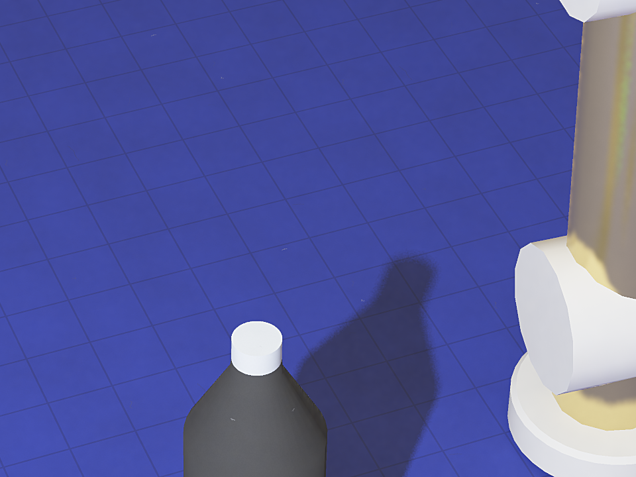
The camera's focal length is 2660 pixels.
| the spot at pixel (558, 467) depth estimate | 6.3 feet |
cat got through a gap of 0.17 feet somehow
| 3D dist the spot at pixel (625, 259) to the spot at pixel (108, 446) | 1.3 feet |
